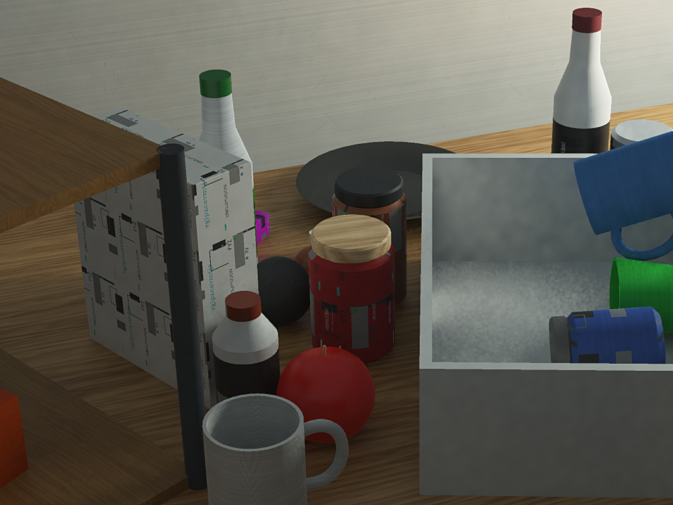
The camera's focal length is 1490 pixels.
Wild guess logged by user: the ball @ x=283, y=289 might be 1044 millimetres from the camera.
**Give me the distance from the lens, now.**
Approximately 1400 millimetres.

